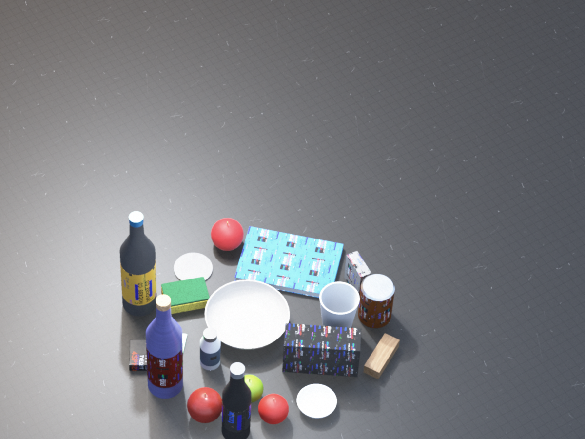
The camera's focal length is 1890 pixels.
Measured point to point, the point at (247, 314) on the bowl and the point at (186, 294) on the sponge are 14 cm apart.
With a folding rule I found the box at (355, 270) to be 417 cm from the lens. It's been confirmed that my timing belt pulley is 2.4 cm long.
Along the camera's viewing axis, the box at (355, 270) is 417 cm out.
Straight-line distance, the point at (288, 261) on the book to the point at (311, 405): 38 cm.
